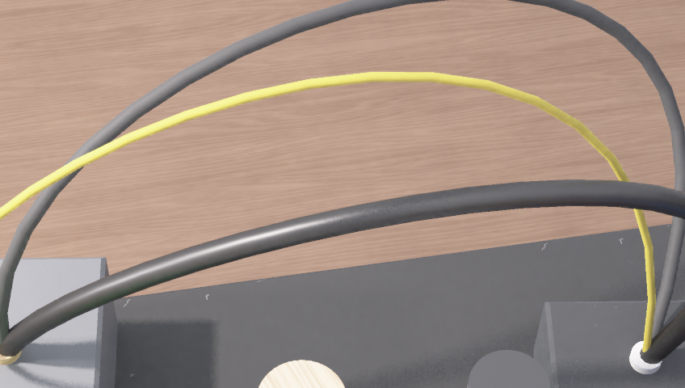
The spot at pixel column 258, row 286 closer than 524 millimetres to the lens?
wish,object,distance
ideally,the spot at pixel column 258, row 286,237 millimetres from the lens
No.
